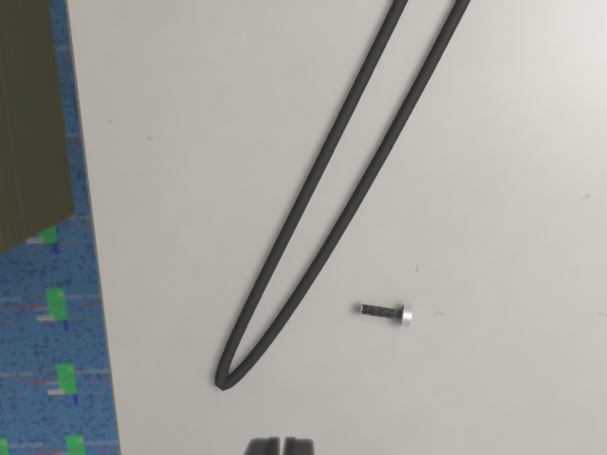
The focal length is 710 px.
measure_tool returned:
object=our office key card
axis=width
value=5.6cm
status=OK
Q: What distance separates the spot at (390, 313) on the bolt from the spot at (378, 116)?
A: 10.3cm.
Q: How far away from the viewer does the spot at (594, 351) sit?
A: 37.9cm.
